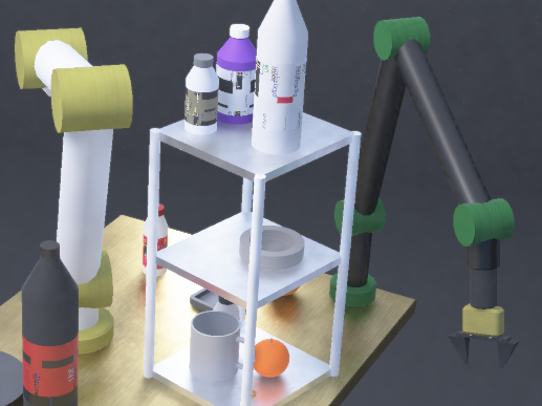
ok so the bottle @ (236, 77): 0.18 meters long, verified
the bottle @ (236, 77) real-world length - 0.18 meters.
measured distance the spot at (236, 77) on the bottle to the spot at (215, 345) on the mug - 0.52 meters.
